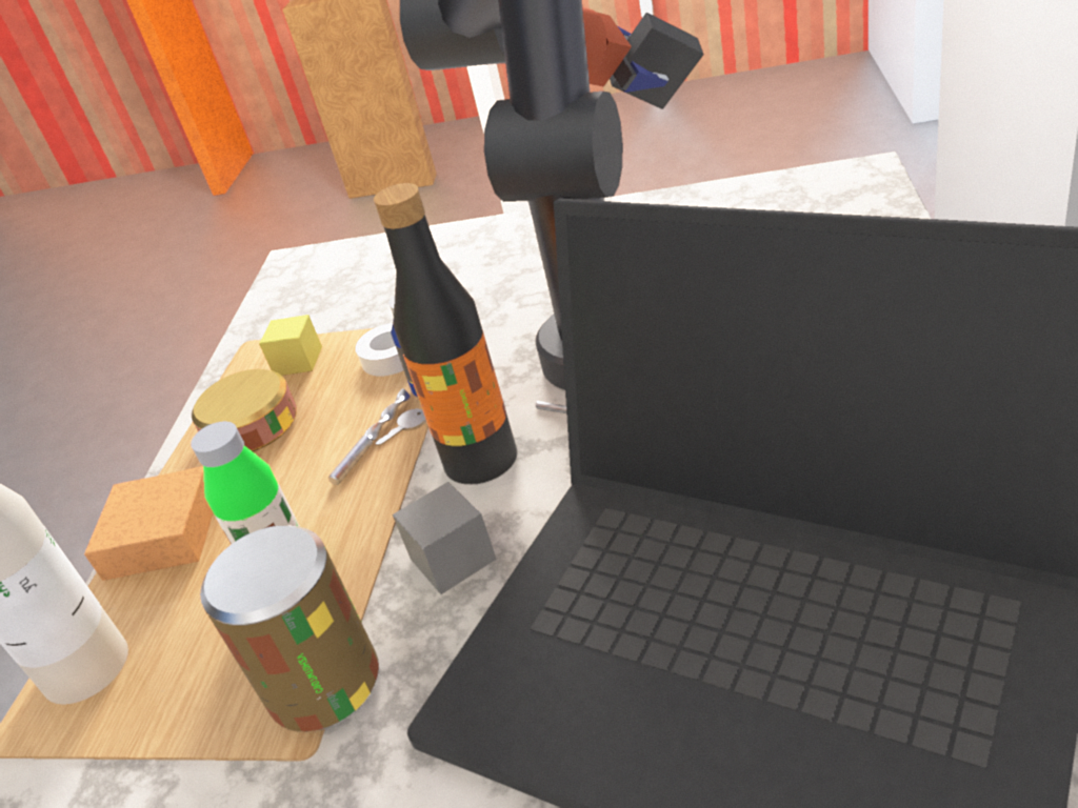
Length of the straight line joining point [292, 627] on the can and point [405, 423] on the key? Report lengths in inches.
About 11.9 in, straight-line.
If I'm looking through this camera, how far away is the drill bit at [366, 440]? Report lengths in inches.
It's 31.7 in away.
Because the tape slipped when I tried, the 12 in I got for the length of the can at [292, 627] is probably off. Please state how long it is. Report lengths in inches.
5 in end to end.
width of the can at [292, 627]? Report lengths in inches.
Looks like 2.8 in.
